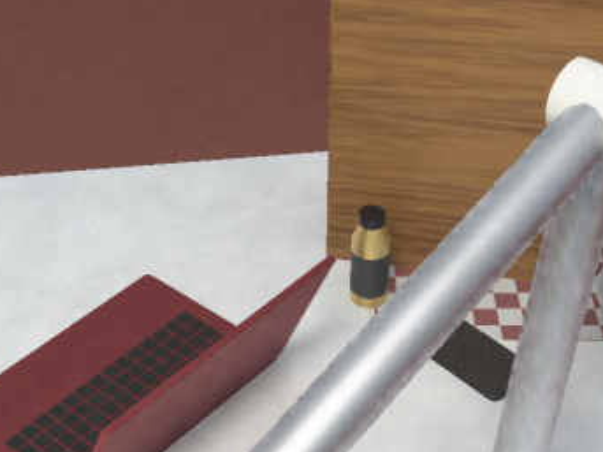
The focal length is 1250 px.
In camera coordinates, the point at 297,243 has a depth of 1561 millimetres.
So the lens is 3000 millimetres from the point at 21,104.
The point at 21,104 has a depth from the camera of 3000 millimetres.
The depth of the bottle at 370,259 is 1428 millimetres.
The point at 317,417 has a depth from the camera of 701 millimetres.
